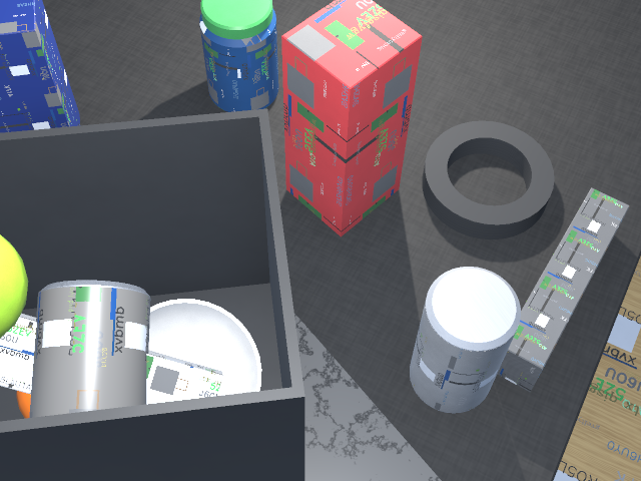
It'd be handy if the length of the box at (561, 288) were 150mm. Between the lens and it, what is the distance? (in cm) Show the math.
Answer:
True size ≈ 18.2 cm
Endpoints: (509, 381), (608, 196)
Size in the image = sqrt((608 - 509)^2 + (381 - 196)^2) = 210 px
Focal length ≈ 890 px
Distance from the camera = focal length * true size / size in the image = 890 * 18.2 / 210 = 77.1 cm
